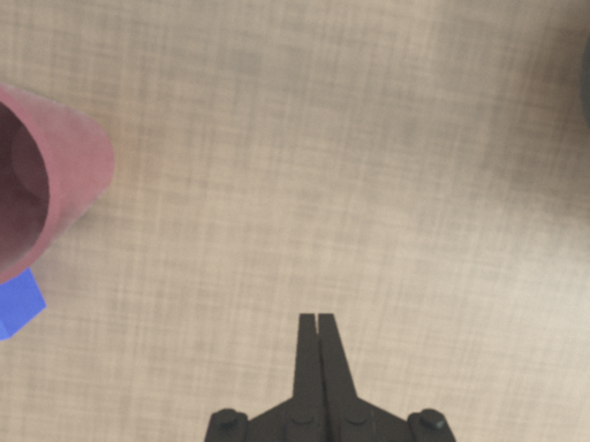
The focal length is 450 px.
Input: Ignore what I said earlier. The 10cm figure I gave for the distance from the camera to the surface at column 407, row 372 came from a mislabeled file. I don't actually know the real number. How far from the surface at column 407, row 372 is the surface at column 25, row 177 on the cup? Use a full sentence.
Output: As the crow flies, the surface at column 25, row 177 on the cup to the surface at column 407, row 372 is 20.8cm.
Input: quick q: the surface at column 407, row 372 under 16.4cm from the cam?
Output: Nope.
